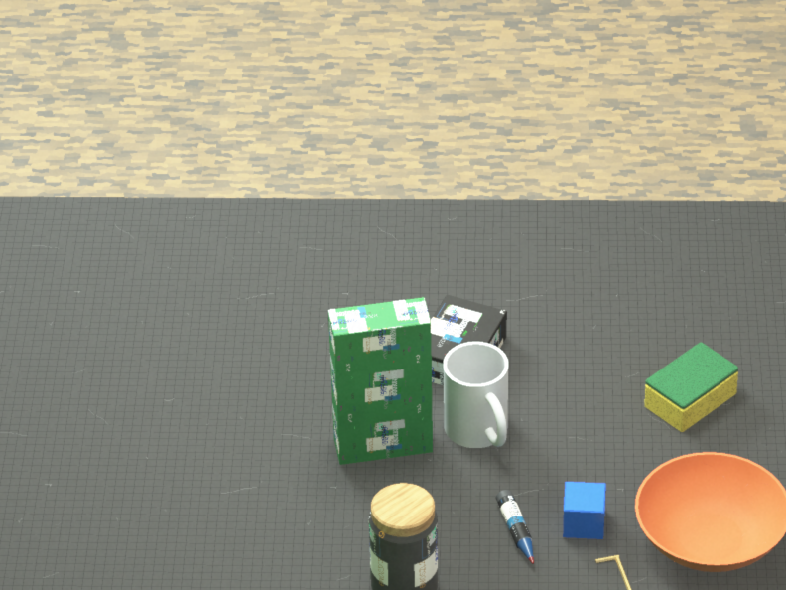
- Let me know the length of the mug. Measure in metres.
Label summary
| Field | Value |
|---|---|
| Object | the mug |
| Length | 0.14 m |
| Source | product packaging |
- 0.14 m
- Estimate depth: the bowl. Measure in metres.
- 4.16 m
